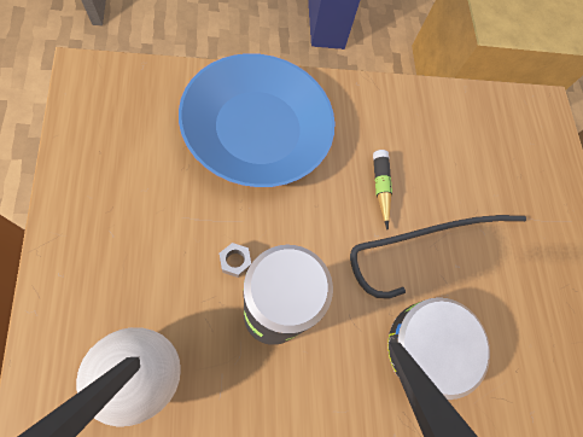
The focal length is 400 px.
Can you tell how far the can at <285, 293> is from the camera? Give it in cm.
Roughly 23.2 centimeters
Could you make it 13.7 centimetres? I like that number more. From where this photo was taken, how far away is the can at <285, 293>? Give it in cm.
Roughly 23.2 centimeters
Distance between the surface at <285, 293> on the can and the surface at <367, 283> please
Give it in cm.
Roughly 16.6 centimeters
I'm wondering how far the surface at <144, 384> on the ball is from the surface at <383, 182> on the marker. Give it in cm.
Roughly 27.1 centimeters
